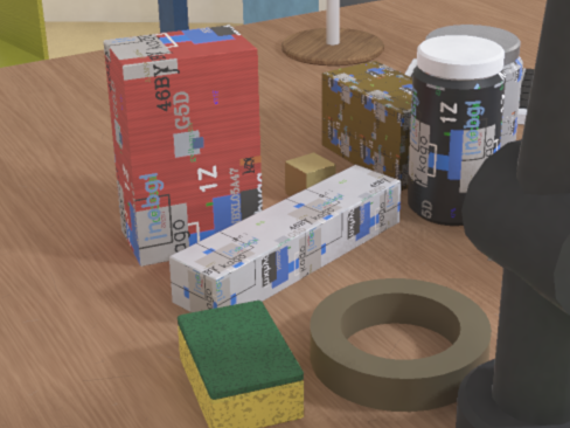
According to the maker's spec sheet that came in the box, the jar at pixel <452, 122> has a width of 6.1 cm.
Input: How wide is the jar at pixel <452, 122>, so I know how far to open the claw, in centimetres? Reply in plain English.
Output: 6.1 cm
